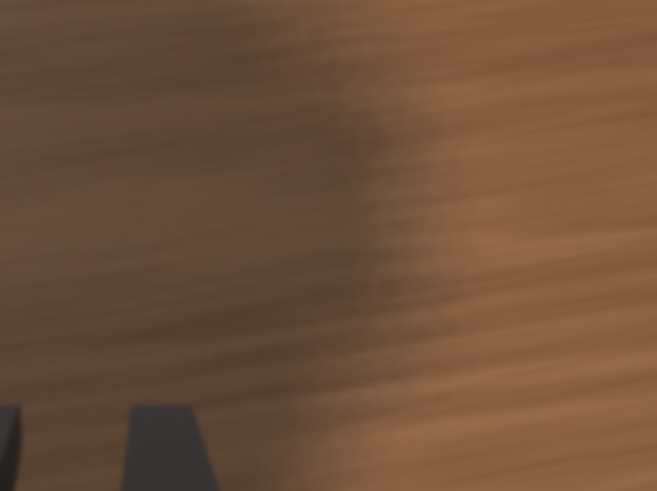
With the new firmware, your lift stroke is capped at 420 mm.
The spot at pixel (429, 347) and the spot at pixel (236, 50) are 44 mm apart.
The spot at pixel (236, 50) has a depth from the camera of 159 mm.
